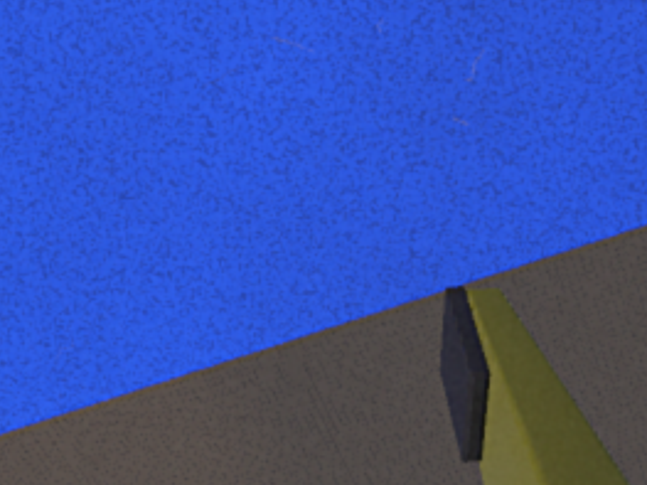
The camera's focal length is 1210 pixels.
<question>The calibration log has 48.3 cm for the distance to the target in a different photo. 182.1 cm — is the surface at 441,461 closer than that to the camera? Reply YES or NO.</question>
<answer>YES</answer>
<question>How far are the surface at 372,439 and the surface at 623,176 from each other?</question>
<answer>approximately 117 cm</answer>
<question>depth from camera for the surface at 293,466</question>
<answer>approximately 149.5 cm</answer>
